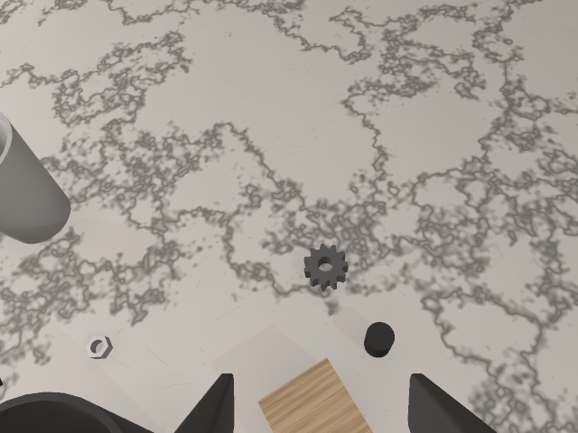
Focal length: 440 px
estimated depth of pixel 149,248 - 12.2 in.
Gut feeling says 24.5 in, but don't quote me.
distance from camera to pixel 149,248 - 12.2 in.
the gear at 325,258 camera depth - 11.2 in.
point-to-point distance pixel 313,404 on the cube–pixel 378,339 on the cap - 2.1 in.
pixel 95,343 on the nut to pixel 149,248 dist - 2.8 in.
